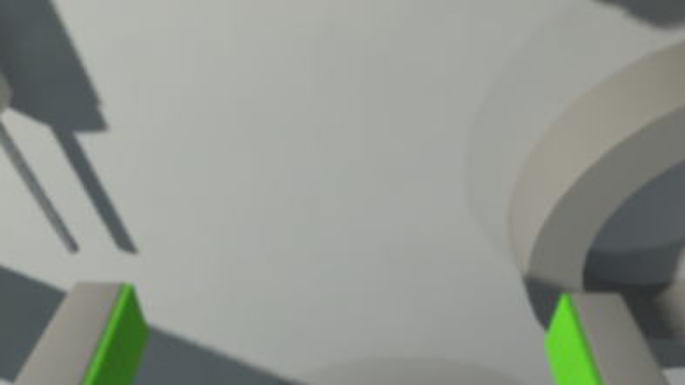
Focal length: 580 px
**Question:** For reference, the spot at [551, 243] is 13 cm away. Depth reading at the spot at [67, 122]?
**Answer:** That's 13.4 cm.

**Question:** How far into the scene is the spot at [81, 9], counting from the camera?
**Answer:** The depth is 11.8 cm.

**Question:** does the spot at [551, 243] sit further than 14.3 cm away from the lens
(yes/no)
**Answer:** No

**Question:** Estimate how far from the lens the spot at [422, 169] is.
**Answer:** 14.2 cm from the camera.

